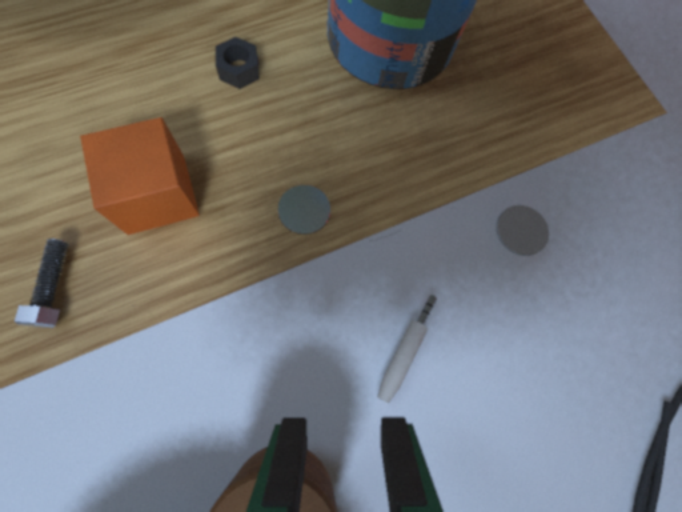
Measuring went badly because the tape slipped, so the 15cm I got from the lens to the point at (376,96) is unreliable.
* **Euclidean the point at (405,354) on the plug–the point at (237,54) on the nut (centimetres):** 16.1
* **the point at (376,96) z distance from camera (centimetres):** 20.2
